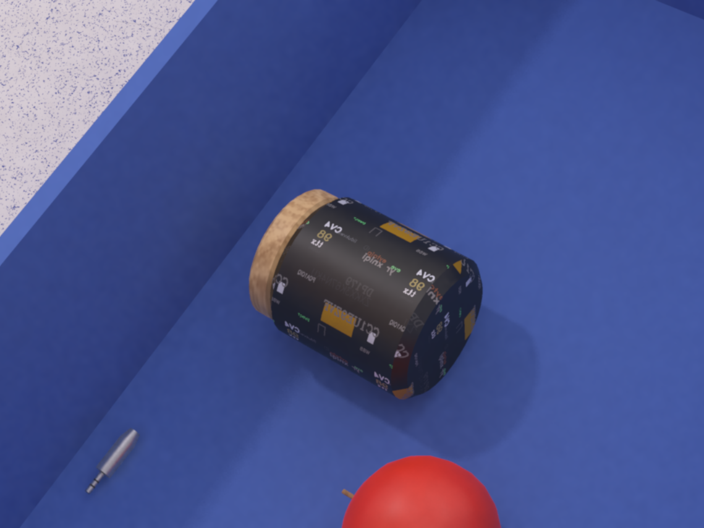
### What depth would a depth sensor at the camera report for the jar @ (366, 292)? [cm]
75.8

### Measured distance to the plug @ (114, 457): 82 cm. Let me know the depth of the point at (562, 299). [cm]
82.3

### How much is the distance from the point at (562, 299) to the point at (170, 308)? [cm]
22.4

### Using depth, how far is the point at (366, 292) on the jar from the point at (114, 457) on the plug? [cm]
17.9

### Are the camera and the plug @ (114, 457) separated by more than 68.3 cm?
Yes.

